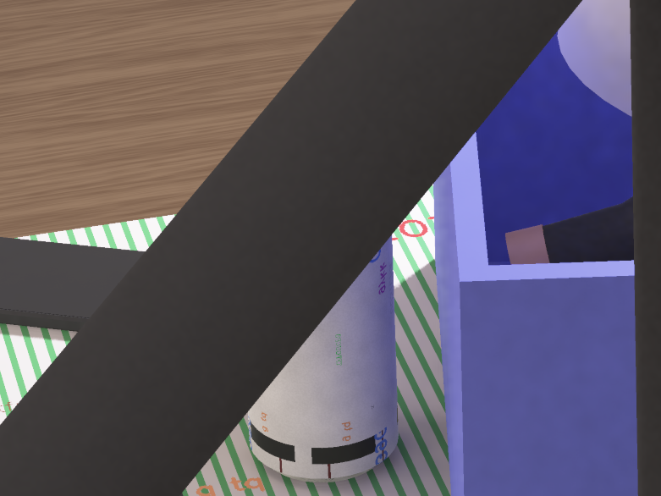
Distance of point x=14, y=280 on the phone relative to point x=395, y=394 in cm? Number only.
24
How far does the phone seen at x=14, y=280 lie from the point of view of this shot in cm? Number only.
171
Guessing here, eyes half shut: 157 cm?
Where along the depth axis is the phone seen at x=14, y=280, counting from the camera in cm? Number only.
171
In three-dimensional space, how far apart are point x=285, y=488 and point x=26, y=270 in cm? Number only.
23
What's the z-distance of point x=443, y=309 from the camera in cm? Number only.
156
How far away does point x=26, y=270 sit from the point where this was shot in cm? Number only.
172
